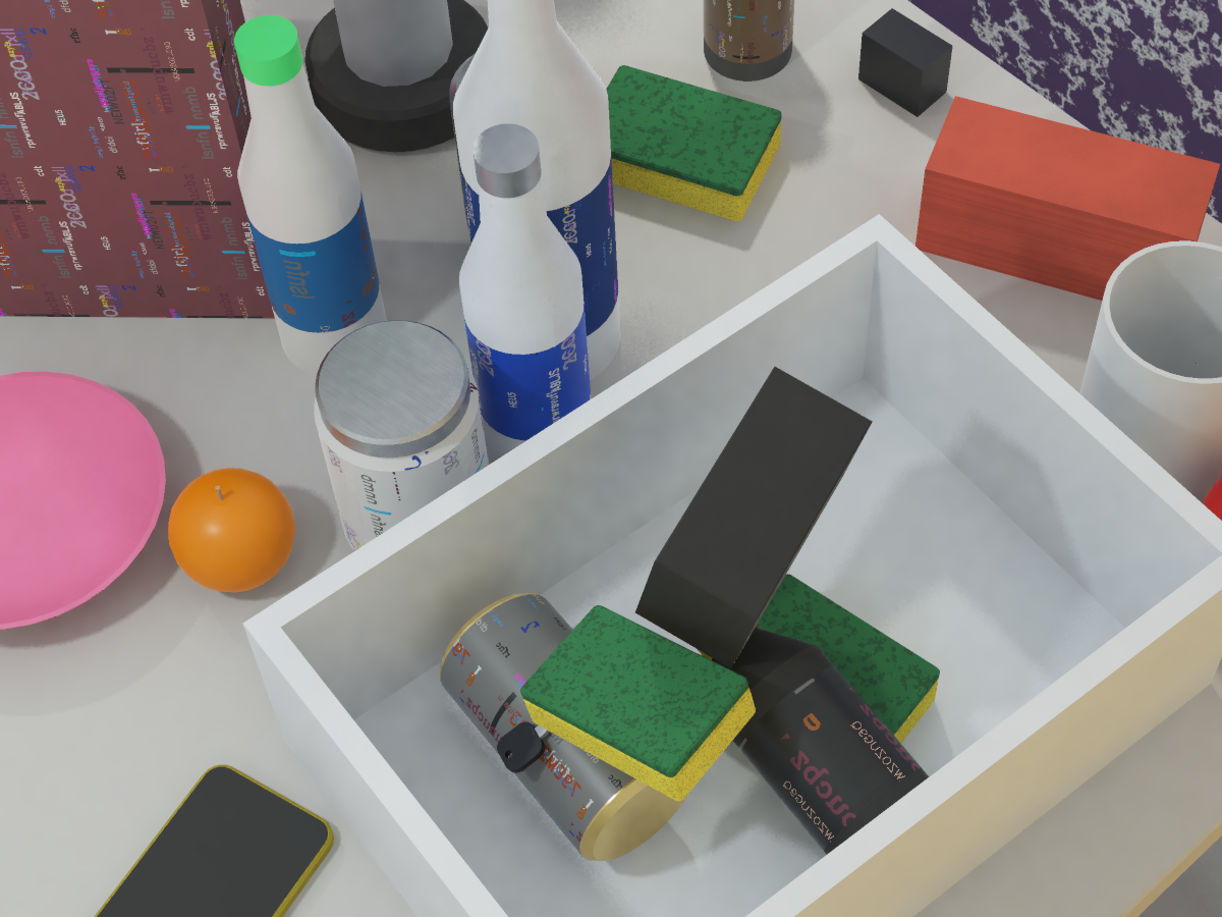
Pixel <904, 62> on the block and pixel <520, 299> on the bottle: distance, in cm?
35.3
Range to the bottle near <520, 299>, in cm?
103.4
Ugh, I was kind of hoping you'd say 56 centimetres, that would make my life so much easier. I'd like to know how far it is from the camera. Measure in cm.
103.4
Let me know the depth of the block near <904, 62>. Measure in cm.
126.8
